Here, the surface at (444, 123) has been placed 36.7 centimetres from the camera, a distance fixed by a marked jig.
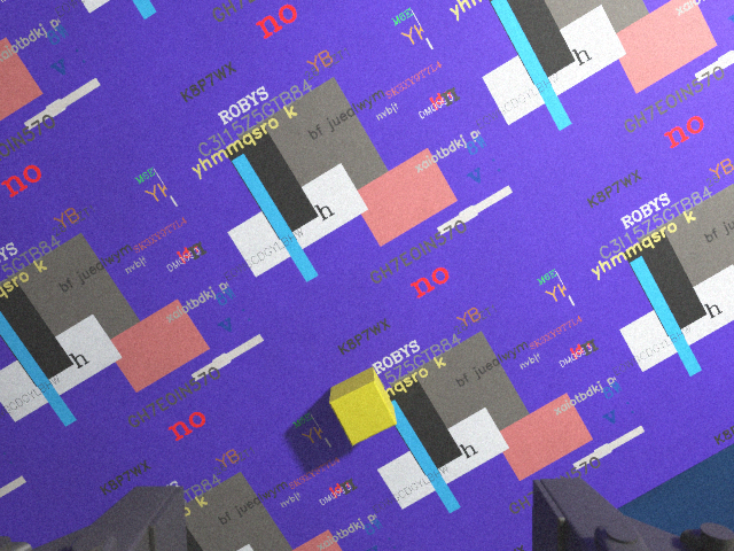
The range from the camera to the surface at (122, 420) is 38.8 centimetres.
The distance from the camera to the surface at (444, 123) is 36.7 centimetres.
